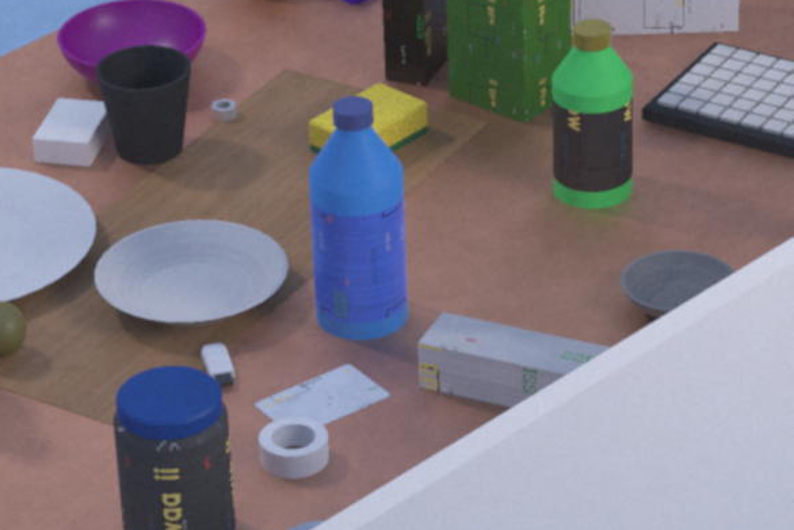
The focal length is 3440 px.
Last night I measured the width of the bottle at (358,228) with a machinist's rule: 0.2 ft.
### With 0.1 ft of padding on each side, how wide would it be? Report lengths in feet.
0.4

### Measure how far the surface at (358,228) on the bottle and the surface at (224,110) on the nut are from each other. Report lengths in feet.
1.1

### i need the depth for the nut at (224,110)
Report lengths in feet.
8.4

